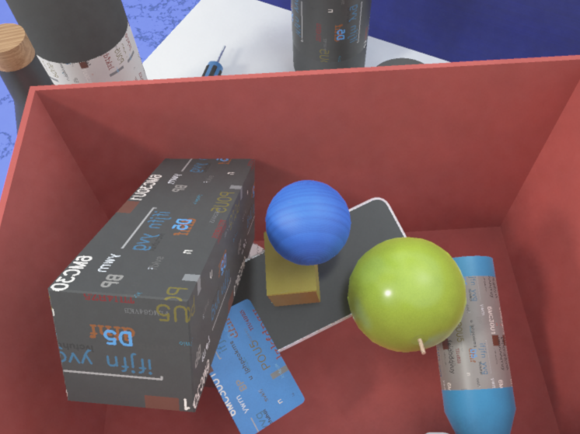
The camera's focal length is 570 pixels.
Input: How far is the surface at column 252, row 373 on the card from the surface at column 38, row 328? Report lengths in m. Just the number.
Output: 0.146
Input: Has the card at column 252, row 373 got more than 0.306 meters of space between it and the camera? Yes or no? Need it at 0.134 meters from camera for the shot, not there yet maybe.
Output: Yes.
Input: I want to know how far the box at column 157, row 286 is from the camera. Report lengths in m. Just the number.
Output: 0.28
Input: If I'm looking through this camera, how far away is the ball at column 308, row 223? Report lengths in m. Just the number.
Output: 0.352
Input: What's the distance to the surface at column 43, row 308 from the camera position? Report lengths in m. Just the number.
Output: 0.373
